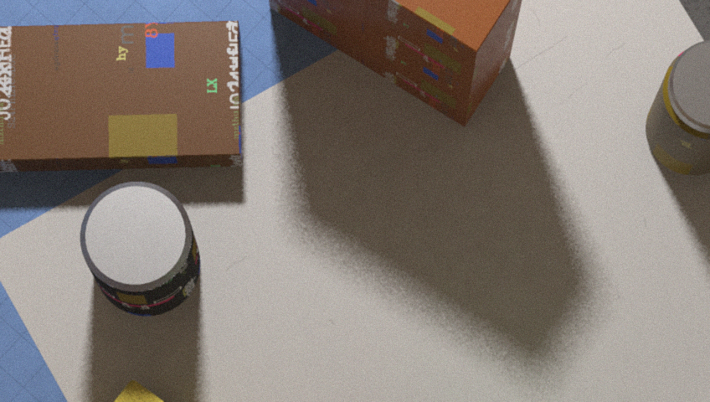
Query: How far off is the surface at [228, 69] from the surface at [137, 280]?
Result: 0.6 feet
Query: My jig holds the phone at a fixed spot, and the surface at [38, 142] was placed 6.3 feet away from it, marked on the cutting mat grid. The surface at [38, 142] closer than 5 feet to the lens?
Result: No
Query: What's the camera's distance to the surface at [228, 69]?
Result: 6.3 feet
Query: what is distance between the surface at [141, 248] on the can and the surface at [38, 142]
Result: 0.5 feet
